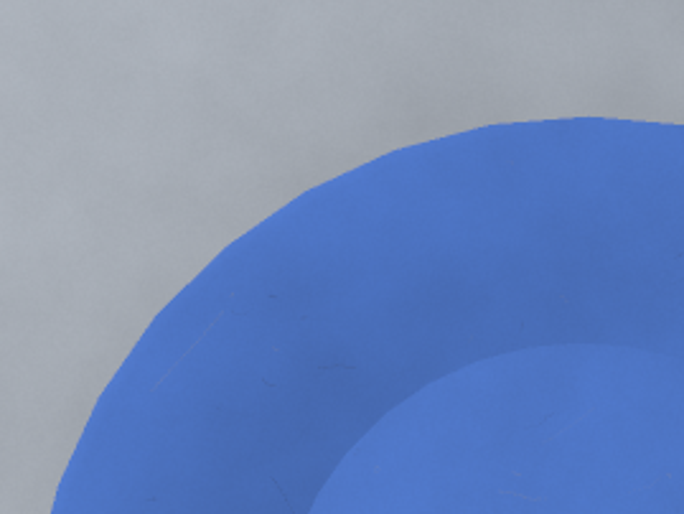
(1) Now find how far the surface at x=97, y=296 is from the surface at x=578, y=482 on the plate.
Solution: 121 millimetres.
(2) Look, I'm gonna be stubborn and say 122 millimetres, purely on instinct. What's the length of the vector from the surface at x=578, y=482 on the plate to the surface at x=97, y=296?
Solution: 121 millimetres.
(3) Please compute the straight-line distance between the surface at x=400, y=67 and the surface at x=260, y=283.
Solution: 59 millimetres.
